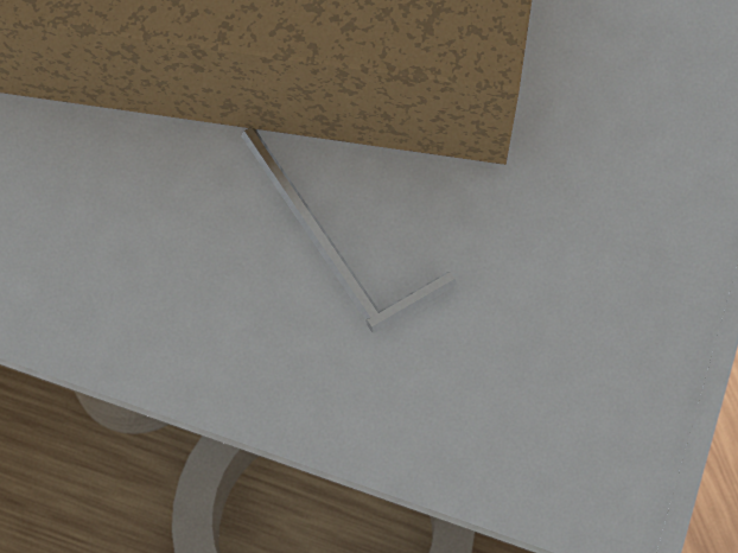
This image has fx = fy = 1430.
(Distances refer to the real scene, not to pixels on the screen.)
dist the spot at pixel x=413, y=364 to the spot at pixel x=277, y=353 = 3.6cm
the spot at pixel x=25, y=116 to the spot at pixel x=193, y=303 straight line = 7.7cm
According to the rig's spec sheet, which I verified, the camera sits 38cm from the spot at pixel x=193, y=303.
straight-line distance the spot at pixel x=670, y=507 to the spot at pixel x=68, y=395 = 25.1cm
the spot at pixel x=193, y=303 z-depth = 38cm
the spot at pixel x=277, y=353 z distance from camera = 37.4cm
